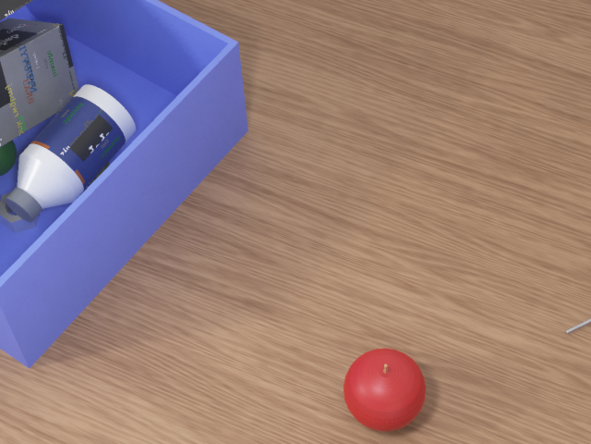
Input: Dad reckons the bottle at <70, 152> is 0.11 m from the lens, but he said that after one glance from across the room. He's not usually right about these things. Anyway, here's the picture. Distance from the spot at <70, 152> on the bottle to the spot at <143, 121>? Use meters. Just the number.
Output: 0.121
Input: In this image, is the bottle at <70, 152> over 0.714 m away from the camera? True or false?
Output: True
